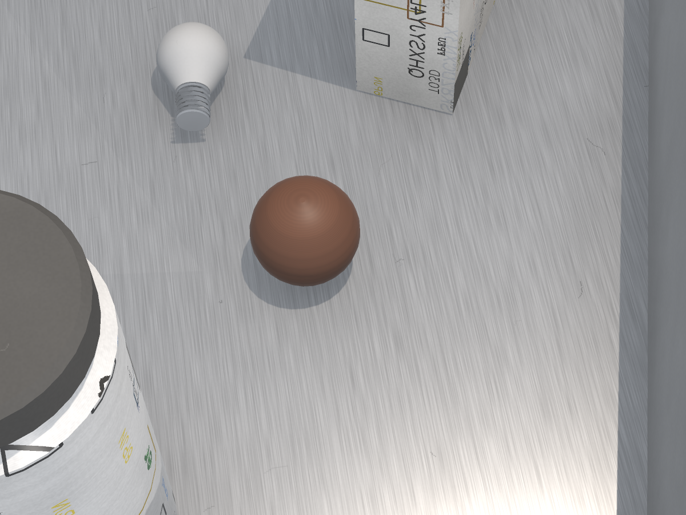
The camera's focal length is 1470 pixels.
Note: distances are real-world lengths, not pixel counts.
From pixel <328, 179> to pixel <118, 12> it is 0.107 meters.
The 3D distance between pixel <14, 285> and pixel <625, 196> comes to 0.24 meters.
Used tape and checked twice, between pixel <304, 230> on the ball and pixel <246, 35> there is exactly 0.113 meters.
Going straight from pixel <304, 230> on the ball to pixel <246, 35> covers 0.113 meters.
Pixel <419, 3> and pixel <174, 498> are 0.173 meters apart.
